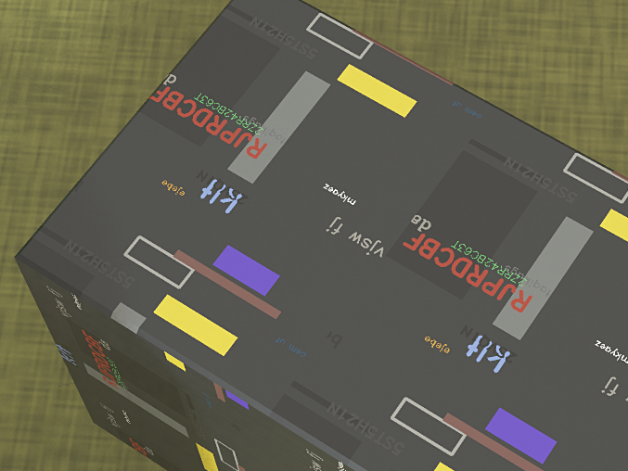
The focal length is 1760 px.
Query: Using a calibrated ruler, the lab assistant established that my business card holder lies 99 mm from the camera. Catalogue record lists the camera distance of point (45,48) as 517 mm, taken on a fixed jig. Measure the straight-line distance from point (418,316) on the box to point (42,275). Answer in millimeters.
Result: 80 mm
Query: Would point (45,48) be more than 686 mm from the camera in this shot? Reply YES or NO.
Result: NO
